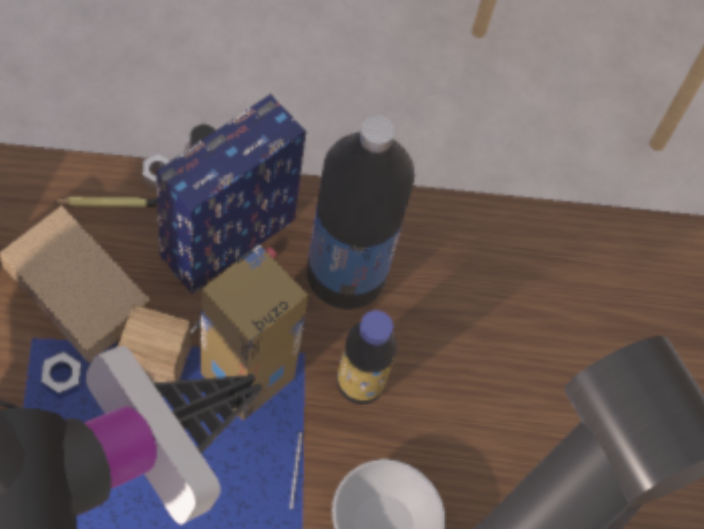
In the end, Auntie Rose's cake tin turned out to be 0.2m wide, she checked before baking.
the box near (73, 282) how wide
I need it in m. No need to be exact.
The span of the box near (73, 282) from edge to edge is 0.1m.
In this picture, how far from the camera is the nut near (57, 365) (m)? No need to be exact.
The camera sees the nut near (57, 365) at a depth of 1.5m.
